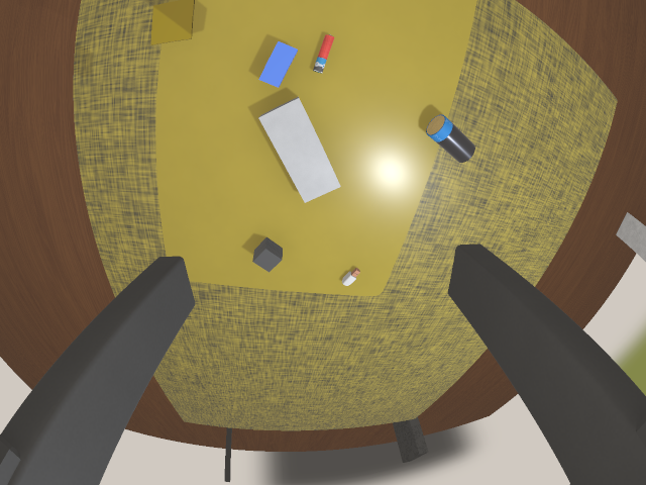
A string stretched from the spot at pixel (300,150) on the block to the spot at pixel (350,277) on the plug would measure 8 in.
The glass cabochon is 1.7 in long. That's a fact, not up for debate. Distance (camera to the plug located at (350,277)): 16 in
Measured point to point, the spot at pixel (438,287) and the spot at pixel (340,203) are 10 in apart.
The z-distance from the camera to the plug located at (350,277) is 16 in.
